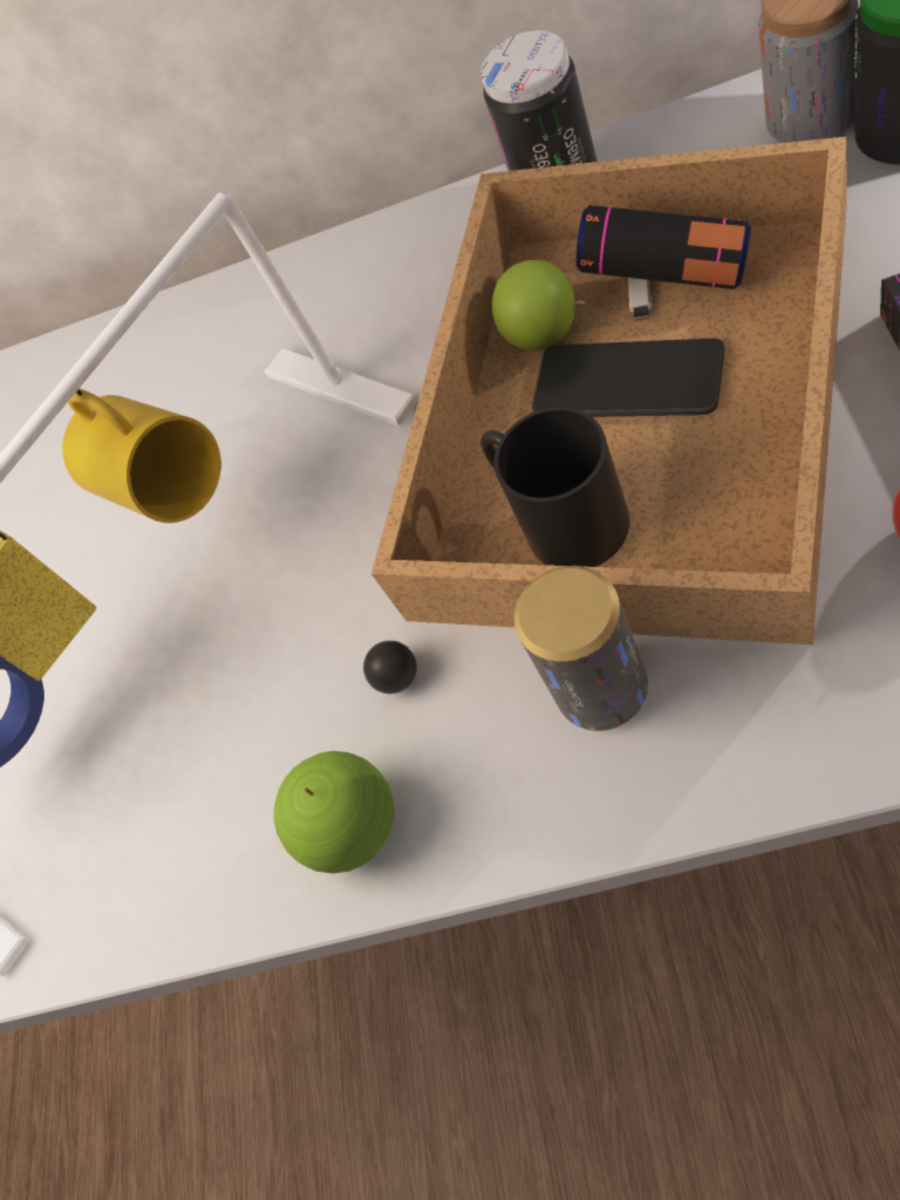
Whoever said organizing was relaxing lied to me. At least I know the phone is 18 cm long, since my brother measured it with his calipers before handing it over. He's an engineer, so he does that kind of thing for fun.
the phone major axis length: 18 cm
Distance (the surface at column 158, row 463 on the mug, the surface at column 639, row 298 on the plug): 51 cm
